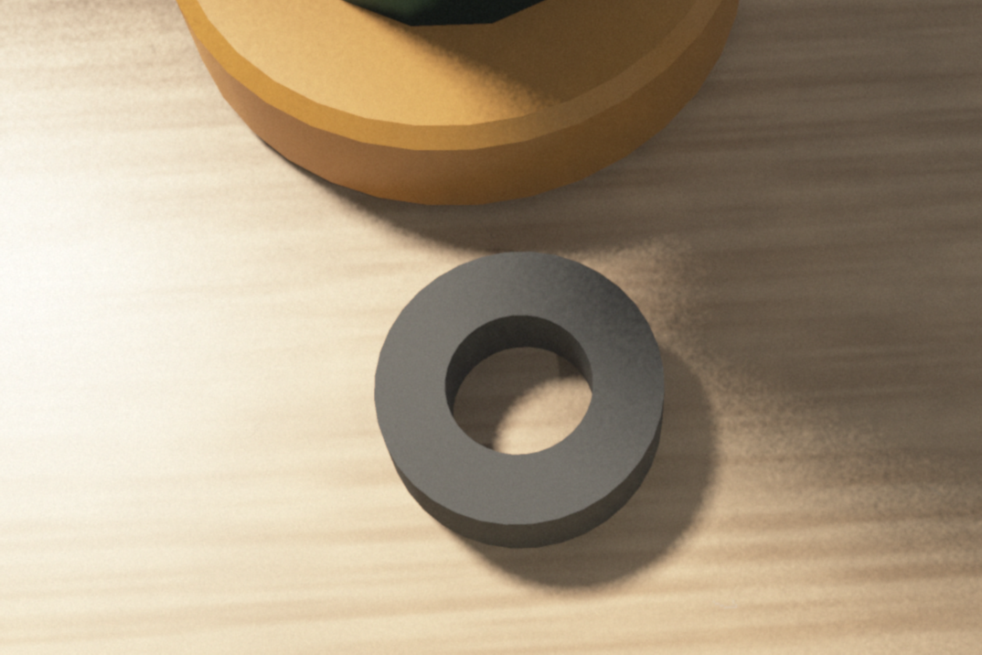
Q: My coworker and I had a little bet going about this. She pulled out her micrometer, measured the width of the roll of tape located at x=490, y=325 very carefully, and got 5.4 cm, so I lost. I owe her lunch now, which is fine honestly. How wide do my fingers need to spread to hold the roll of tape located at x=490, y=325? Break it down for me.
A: Physical size: about 5.4 cm (as stated)
Answer: 5.4 cm
